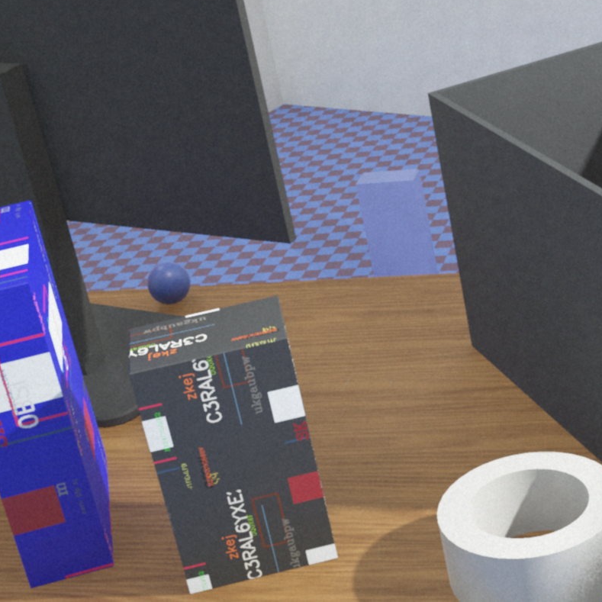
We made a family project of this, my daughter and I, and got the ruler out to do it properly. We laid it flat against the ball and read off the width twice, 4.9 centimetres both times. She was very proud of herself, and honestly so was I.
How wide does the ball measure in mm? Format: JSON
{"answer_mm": 49}
